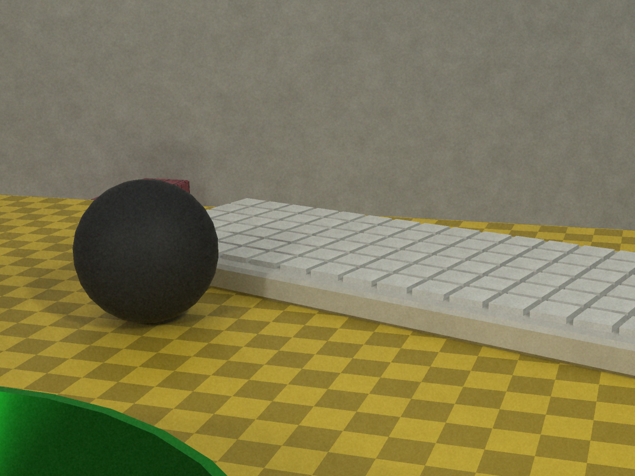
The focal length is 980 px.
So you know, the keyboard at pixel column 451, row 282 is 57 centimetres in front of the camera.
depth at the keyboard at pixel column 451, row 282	57 centimetres
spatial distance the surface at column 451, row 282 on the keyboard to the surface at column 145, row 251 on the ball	17.7 centimetres
